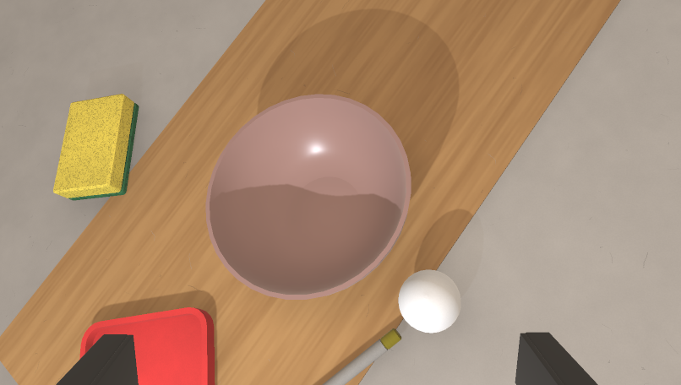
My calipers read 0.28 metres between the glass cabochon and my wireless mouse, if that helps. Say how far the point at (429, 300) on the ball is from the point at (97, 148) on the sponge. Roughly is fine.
0.32 metres or so.
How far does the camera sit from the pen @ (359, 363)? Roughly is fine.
The camera is 0.33 metres from the pen @ (359, 363).
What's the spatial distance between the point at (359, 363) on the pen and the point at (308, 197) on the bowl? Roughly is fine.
approx 0.13 metres
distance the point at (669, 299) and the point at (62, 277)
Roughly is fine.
0.46 metres or so.
